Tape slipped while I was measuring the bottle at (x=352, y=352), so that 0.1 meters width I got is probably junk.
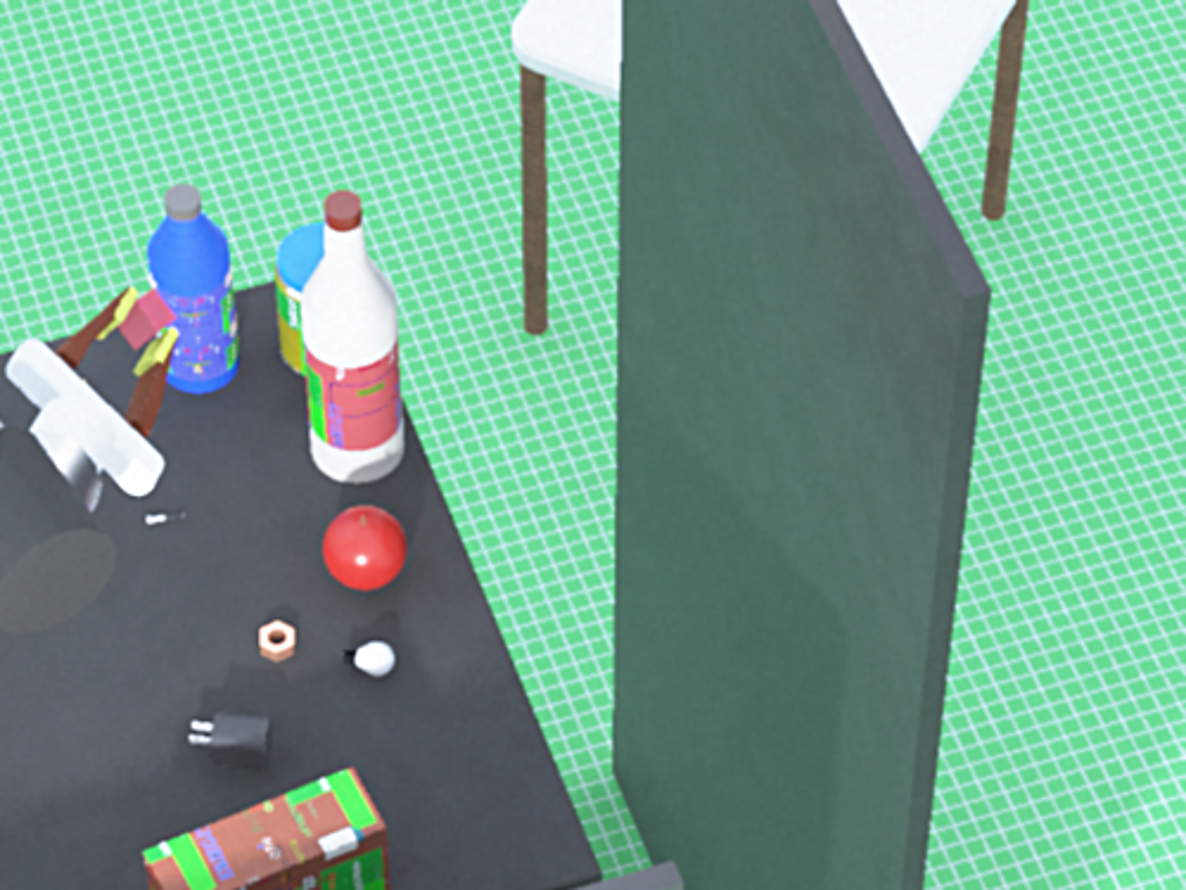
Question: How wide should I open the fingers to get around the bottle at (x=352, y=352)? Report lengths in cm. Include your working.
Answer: Distance ≈ 355.6 cm
Edges: (305, 338), (398, 333)
Size in the image = √((398 − 305)² + (338 − 333)²) = 93 px
Focal length ≈ 4490 px
Physical size = distance × size in the image / focal length = 355.6 × 93 / 4490 = 7.4 cm
